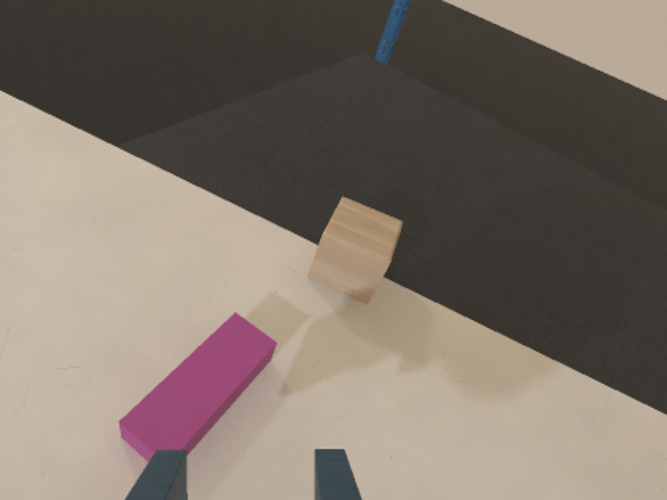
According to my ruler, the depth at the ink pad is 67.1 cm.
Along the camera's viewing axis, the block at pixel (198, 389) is 17.6 cm out.
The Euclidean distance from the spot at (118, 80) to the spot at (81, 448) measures 217.6 cm.
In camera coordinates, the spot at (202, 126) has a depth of 33.2 cm.
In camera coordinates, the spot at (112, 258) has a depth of 22.6 cm.
